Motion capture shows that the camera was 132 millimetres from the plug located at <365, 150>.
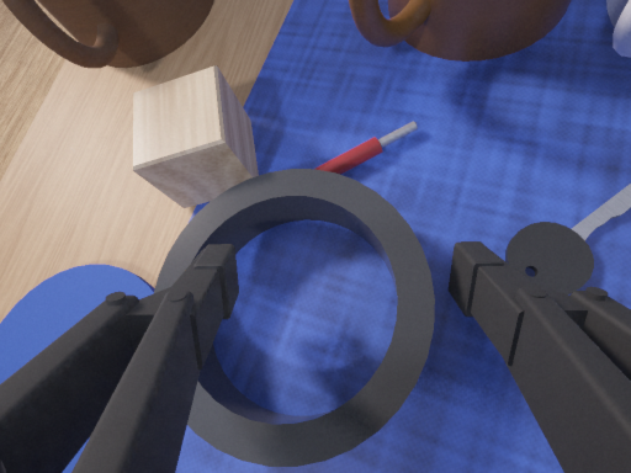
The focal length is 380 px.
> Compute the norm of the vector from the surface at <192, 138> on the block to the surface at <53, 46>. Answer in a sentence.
I get 70 millimetres.
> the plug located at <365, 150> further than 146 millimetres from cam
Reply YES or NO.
NO.
